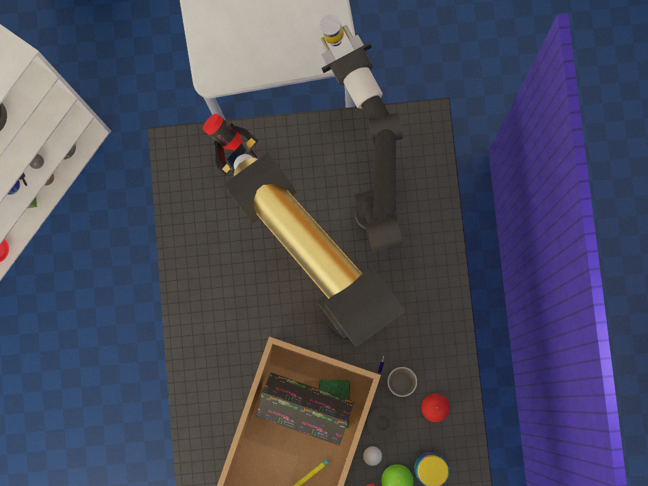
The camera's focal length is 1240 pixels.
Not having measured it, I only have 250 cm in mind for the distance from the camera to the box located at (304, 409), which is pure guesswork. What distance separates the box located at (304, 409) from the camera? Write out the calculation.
Physical size ≈ 19.4 cm
Edges: (262, 394), (346, 423)
Size in pixels = √((346 − 262)² + (423 − 394)²) = 89 px
Distance = focal length × physical size ÷ size in pixels = 1240 × 19.4 ÷ 89 = 270.3 cm
